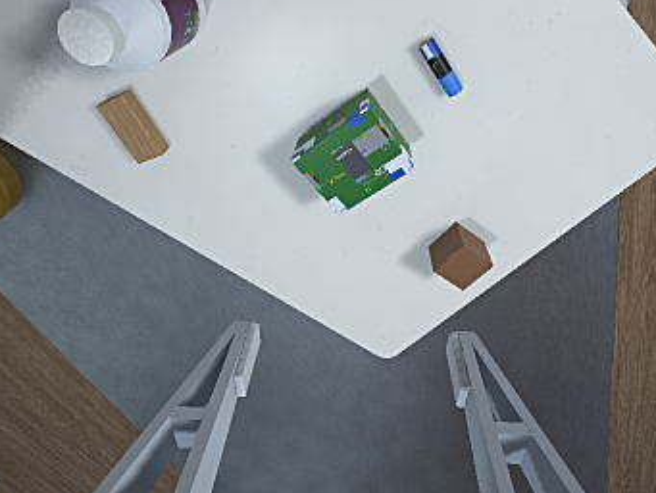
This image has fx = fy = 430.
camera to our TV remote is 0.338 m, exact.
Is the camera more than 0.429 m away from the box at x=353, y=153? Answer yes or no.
No
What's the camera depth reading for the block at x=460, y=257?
Roughly 0.411 m.
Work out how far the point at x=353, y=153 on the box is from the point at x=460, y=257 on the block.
roughly 0.154 m
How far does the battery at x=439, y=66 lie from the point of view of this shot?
About 0.331 m from the camera.
